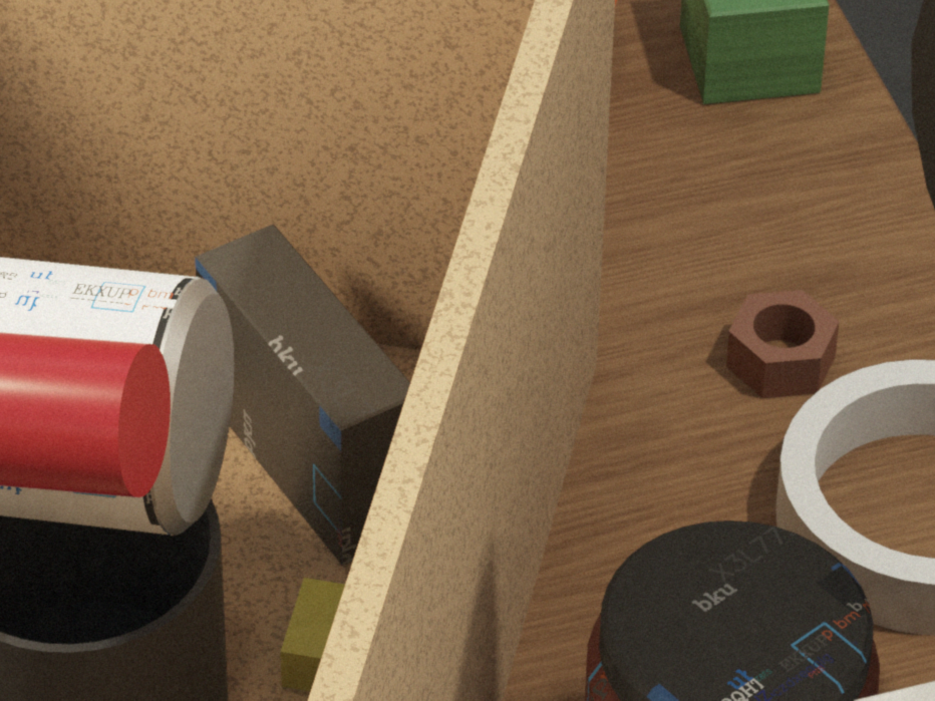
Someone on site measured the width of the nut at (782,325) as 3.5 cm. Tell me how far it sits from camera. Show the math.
Physical span ≈ 3.5 cm (from the question)
Endpoints: (729, 339), (836, 348)
Span in pixels = √((836 − 729)² + (348 − 339)²) = 107 px
Focal length ≈ 4110 px
Distance = focal length × physical span ÷ span in pixels = 4110 × 3.5 ÷ 107 = 134.4 cm
